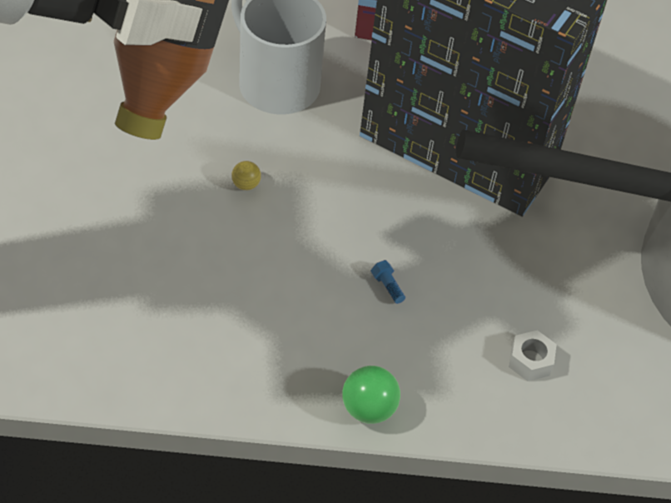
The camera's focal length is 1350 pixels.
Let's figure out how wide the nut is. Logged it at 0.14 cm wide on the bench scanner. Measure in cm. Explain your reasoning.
0.14 cm can't be right, so I'll go by the picture.
Distance: about 102.7 cm
Edge pixels: (510, 352), (554, 359)
Span in pixels = sqrt((554 - 510)^2 + (359 - 352)^2) = 45 px
True span = distance * span in pixels / focal length = 102.7 * 45 / 1350 = 3.4 cm
